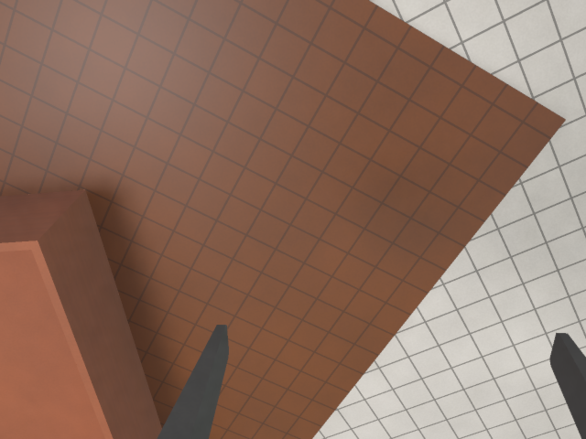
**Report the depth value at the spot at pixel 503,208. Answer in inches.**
9.4 inches.

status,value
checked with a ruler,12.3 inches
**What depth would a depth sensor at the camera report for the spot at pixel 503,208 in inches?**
12.3 inches.

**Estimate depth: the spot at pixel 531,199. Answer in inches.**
12.1 inches.

